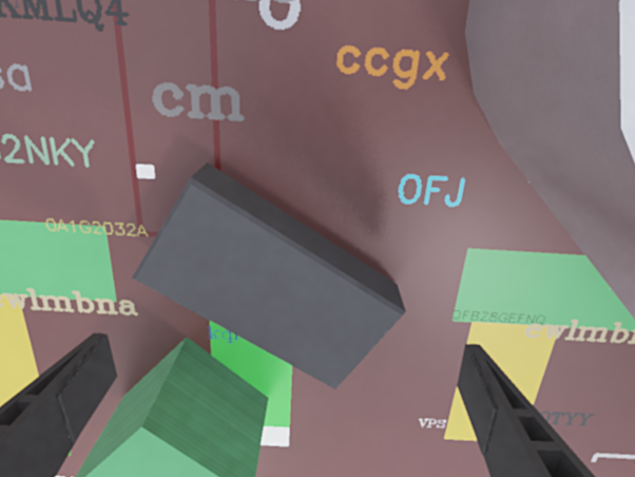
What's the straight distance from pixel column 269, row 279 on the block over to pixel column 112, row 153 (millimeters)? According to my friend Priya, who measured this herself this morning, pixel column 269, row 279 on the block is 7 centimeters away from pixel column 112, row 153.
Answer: 70
